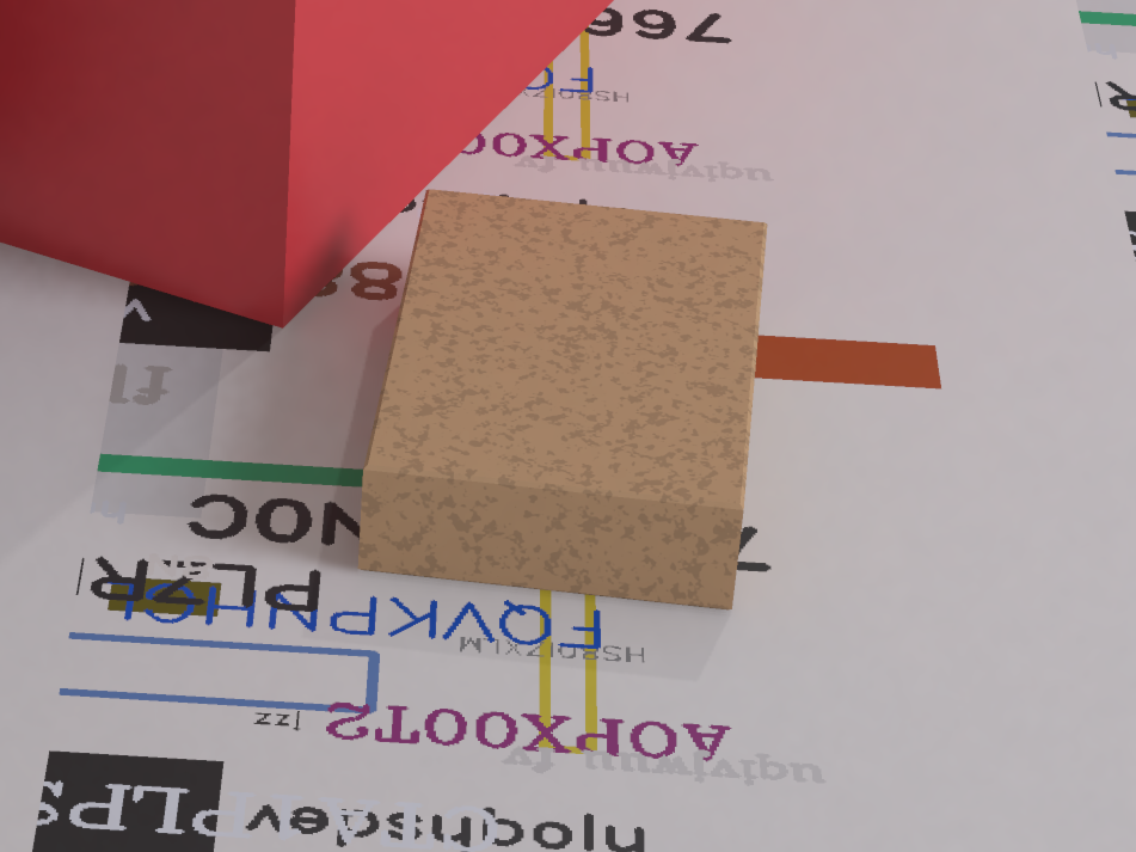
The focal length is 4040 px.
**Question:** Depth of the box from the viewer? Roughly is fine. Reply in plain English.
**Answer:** The distance between the lens and the box is 82 centimeters.

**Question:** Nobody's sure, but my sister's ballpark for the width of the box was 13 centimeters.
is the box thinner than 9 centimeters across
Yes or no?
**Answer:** Yes

